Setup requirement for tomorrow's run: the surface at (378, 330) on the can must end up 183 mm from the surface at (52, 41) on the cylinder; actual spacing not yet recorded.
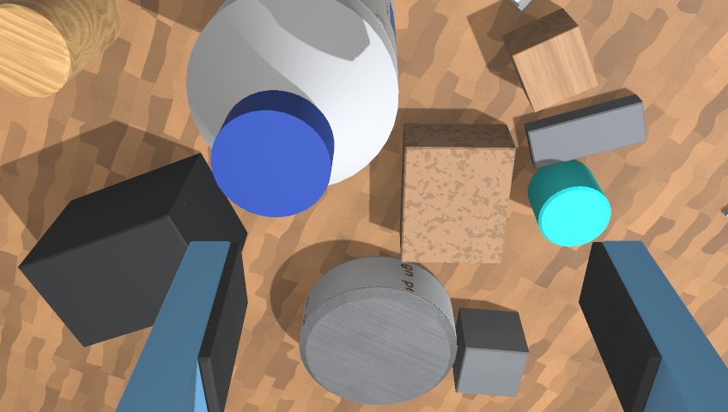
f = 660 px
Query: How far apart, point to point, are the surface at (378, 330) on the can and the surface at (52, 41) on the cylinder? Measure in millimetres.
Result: Roughly 201 mm
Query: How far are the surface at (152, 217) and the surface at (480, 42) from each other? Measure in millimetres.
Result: Roughly 165 mm
